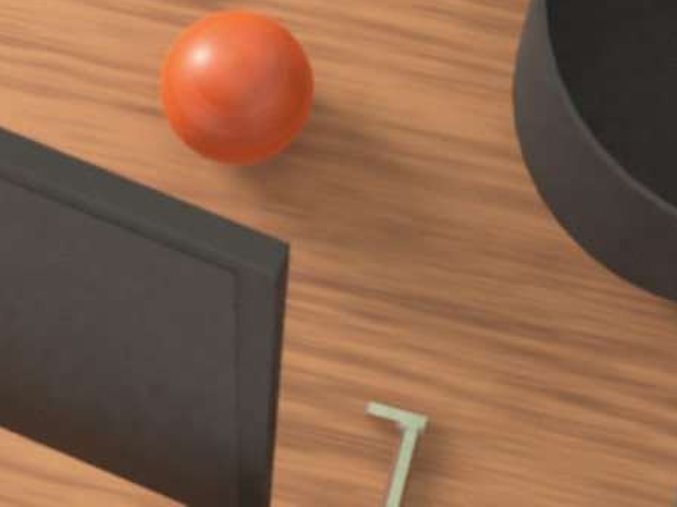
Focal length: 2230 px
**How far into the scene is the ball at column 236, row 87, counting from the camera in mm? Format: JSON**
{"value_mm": 931}

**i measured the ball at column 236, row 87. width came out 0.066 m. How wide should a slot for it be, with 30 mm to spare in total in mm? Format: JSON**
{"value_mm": 96}

